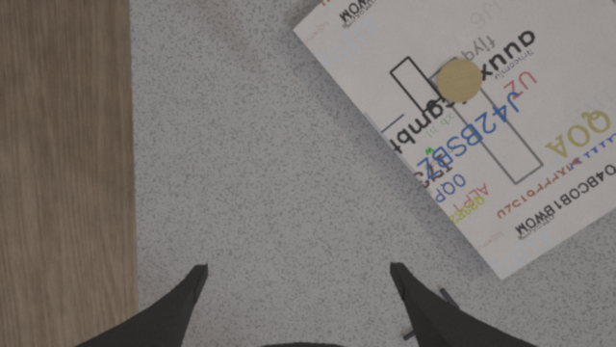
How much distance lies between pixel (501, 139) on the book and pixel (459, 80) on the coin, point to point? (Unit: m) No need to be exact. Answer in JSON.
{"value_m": 0.04}
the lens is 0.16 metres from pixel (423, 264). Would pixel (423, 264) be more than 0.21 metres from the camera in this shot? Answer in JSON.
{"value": false}
